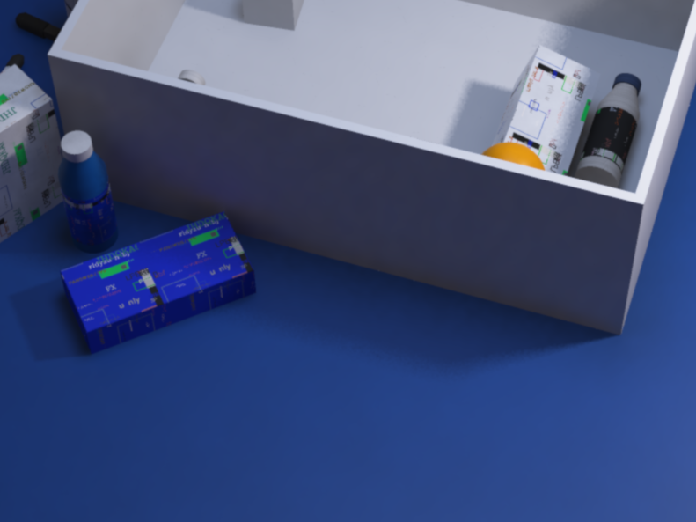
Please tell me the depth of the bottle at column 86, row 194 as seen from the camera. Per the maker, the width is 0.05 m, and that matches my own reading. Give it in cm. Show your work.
Physical size = 5.0 cm, as given
Opposite edges: (63, 196), (109, 187)
Size in pixels = √((109 − 63)² + (196 − 187)²) = 47 px
Focal length ≈ 1910 px
Distance = focal length × physical size / size in pixels = 1910 × 5.0 / 47 = 203.2 cm
